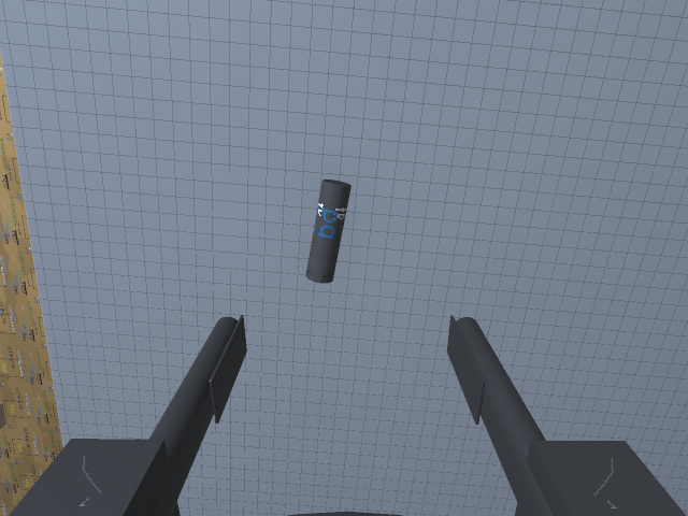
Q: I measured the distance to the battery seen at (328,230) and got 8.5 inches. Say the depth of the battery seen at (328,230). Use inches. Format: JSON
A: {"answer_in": 8.5}
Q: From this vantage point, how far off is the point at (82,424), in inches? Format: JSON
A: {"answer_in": 10.8}
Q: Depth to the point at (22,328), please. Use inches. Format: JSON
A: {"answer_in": 55.4}
